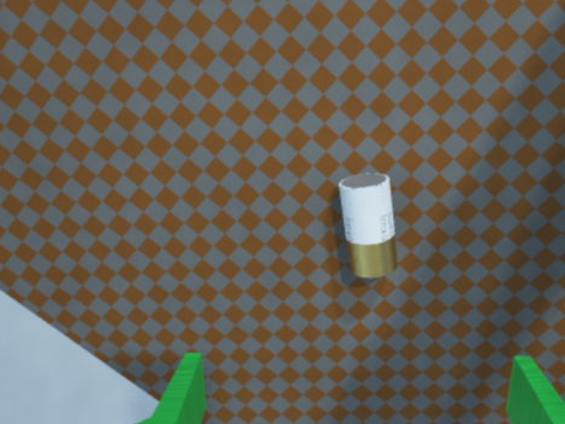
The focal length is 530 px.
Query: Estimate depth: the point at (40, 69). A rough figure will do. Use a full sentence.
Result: The z-distance from the camera to the point at (40, 69) is 0.28 meters.
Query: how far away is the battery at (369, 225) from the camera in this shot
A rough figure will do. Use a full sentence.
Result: Relative to the camera, the battery at (369, 225) sits at a depth of 0.27 meters.
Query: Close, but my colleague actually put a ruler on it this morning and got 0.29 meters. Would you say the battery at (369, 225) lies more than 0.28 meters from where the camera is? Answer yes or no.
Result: yes
